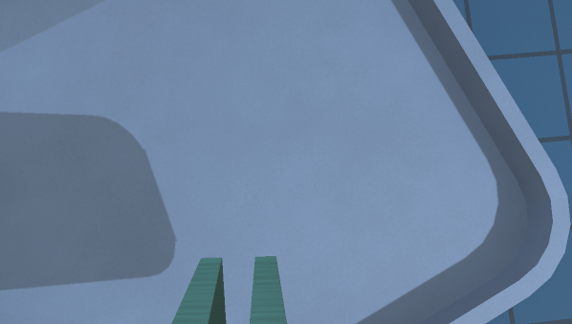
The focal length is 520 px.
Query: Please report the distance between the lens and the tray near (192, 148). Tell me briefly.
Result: Maybe 0.181 m.
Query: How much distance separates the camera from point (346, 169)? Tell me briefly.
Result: I'd say 0.183 m.
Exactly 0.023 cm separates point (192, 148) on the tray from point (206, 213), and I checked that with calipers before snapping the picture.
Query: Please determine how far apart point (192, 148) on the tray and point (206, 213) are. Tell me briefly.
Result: About 0.023 m, going by the photo. Is 0.023 cm a typo?
